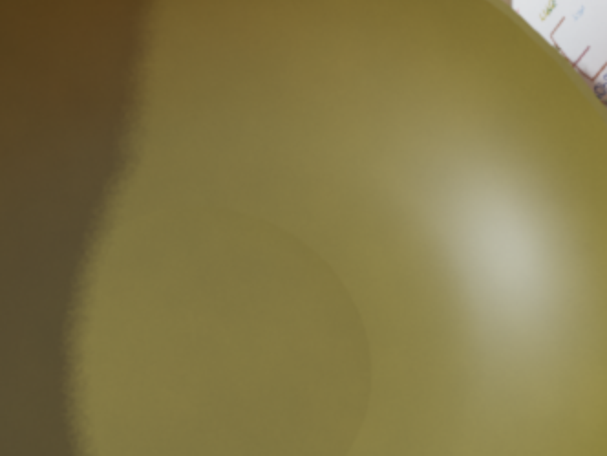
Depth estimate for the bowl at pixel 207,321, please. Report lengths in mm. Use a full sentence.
The bowl at pixel 207,321 sits 262 millimeters from the camera.

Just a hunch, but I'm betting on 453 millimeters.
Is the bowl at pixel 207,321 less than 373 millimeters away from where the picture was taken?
yes

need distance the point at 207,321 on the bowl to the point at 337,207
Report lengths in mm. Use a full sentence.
The point at 207,321 on the bowl and the point at 337,207 are 47 millimeters apart.

